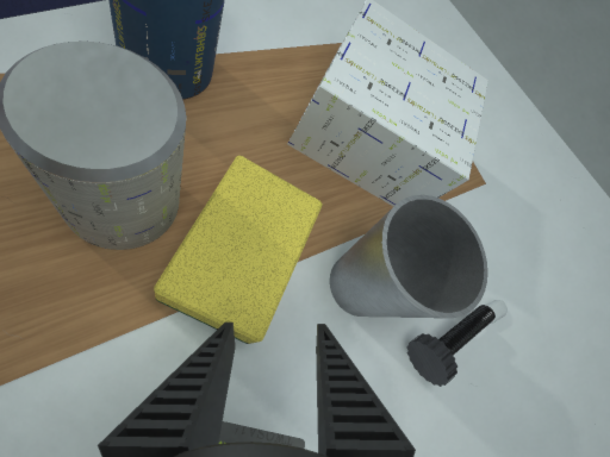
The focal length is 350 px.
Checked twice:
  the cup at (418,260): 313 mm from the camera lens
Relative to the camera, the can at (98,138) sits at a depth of 175 mm.
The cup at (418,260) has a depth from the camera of 313 mm.
